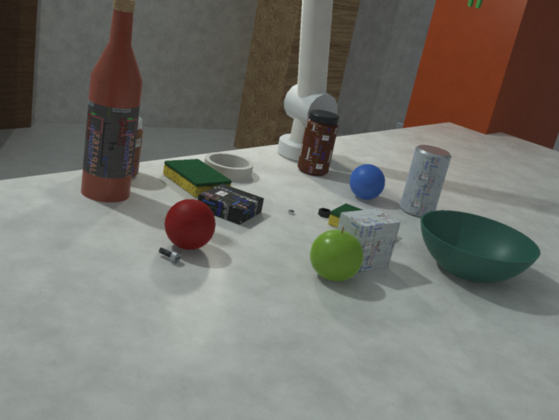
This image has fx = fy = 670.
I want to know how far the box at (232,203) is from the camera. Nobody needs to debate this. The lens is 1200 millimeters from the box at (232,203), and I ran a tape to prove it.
1200 millimeters
